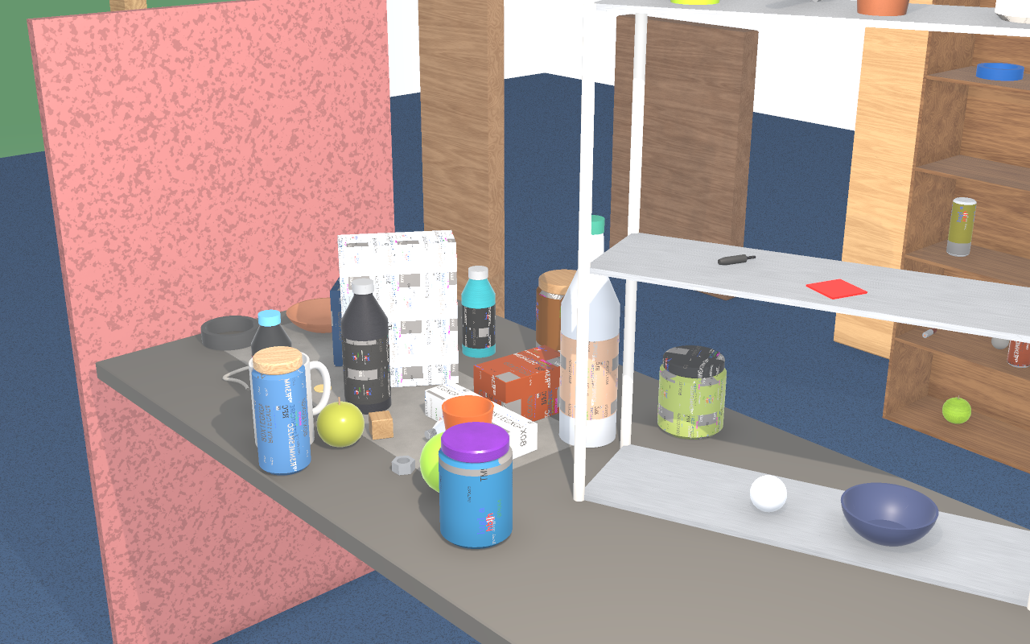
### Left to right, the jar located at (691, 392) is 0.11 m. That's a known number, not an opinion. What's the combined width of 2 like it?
0.22 m

